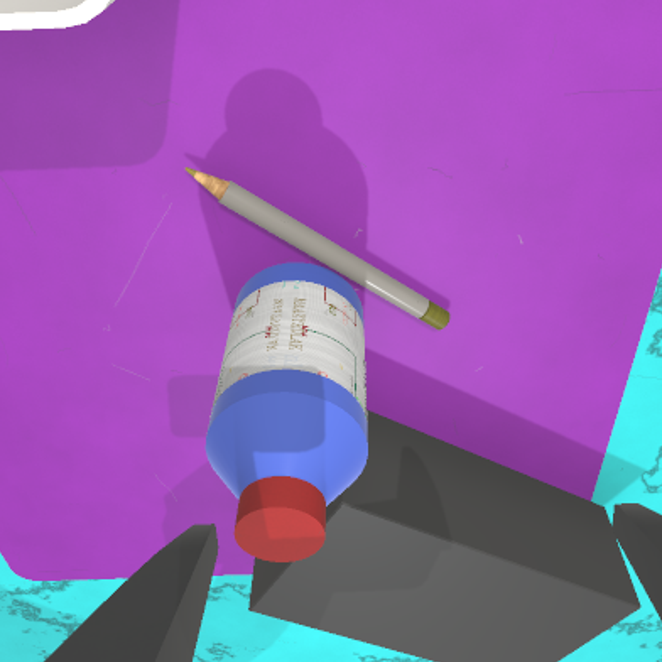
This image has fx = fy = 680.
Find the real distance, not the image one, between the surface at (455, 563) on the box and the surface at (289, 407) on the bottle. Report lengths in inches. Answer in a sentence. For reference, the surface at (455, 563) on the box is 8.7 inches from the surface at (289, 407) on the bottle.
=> Measured point to point, the surface at (455, 563) on the box and the surface at (289, 407) on the bottle are 8.7 inches apart.
